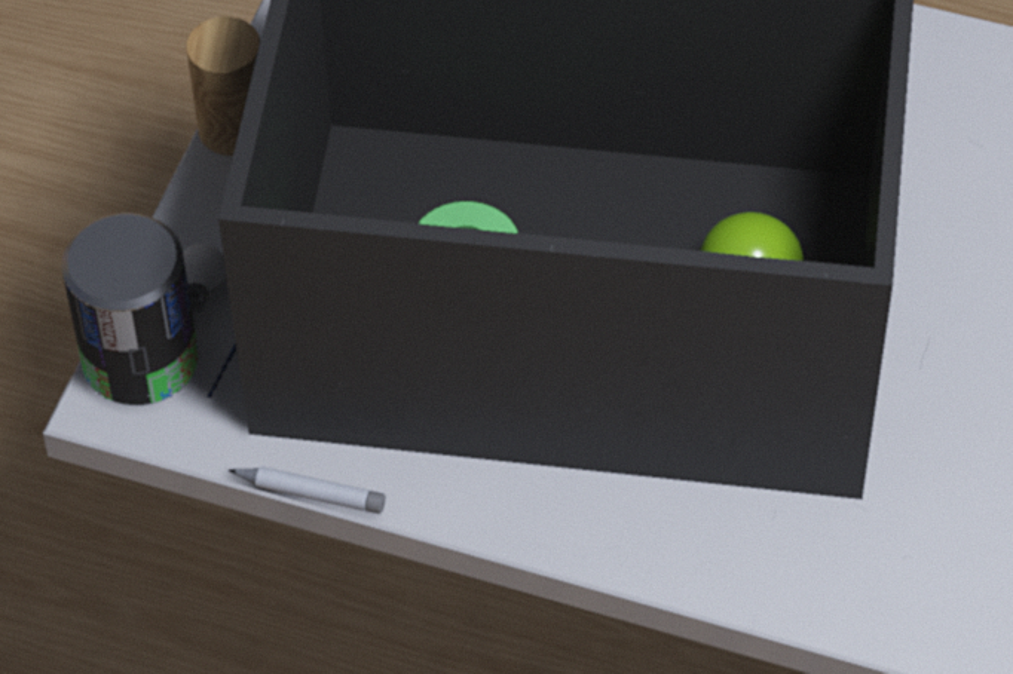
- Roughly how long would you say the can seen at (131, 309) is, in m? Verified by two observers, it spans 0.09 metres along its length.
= 0.09
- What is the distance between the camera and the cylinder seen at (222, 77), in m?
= 1.46
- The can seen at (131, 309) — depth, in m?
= 1.36
